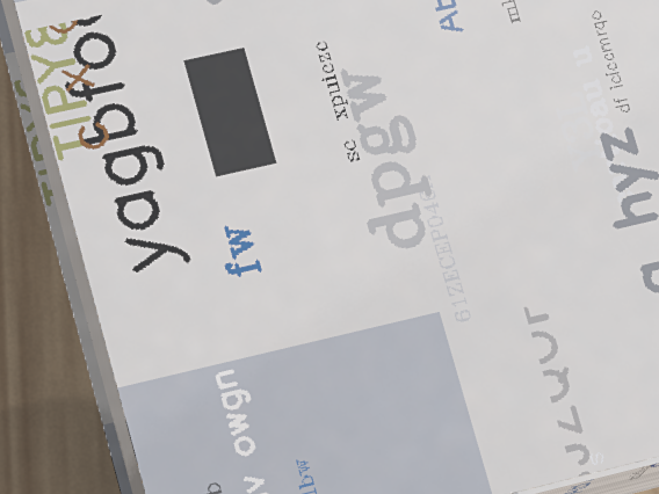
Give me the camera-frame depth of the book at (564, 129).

68.1 cm.

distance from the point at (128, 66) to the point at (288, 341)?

5.8 cm.

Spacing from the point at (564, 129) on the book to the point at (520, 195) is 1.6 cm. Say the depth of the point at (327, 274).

68.1 cm.

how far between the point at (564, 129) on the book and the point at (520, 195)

1.6 cm.

